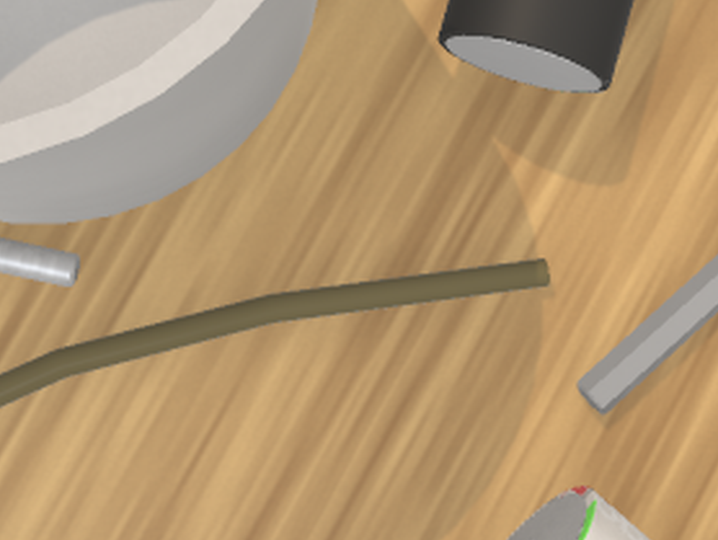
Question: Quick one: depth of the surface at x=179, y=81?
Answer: roughly 0.113 metres

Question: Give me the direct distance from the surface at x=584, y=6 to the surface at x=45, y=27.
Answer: roughly 0.077 metres

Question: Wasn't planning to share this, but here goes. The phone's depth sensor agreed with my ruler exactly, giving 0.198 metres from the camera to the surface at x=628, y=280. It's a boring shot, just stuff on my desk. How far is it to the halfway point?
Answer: 0.099 metres

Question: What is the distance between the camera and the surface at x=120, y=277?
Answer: roughly 0.192 metres

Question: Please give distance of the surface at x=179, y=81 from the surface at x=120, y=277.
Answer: roughly 0.084 metres

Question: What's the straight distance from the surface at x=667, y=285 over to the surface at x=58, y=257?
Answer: roughly 0.091 metres

